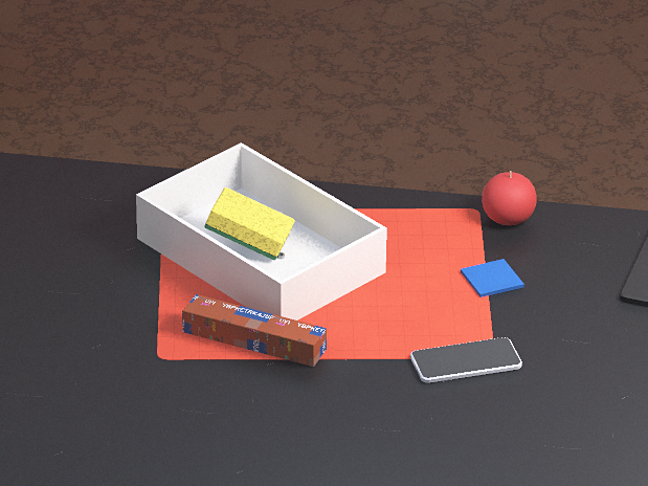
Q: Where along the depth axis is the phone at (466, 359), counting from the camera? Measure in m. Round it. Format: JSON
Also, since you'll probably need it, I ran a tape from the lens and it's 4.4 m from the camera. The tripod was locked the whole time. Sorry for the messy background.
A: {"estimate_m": 4.4}
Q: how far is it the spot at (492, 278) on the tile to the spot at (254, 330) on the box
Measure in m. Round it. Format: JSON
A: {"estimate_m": 0.4}
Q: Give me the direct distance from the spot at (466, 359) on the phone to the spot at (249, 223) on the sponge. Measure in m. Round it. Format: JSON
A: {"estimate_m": 0.4}
